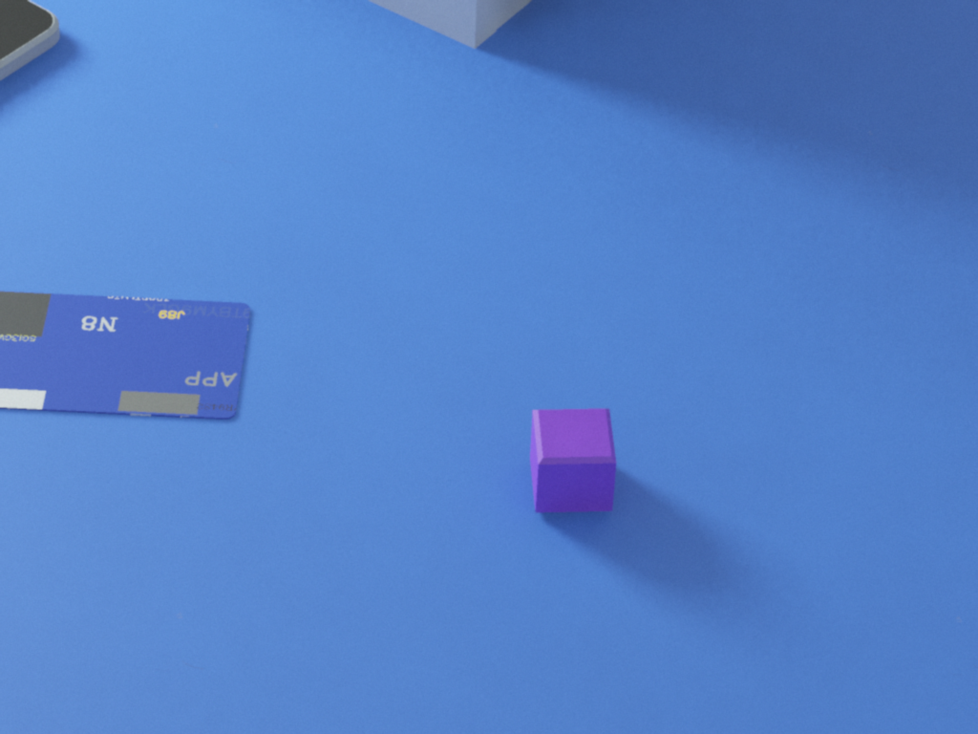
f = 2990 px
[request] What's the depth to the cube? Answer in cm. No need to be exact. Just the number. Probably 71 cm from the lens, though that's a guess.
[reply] 89
